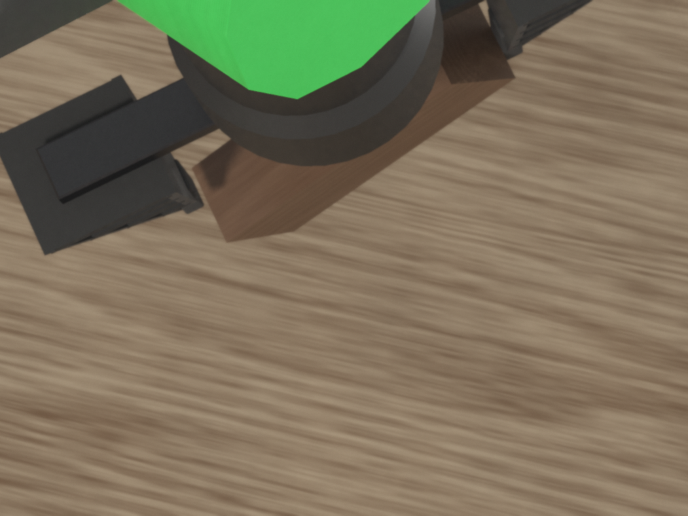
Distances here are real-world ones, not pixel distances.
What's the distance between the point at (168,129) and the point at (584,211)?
About 39 cm.
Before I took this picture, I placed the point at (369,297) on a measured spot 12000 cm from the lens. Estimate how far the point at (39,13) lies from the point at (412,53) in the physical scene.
Somewhere around 18.3 cm.
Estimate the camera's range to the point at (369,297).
About 92.7 cm, going by the photo. Is 12000 cm a typo?
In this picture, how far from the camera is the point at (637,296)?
Somewhere near 92.7 cm.
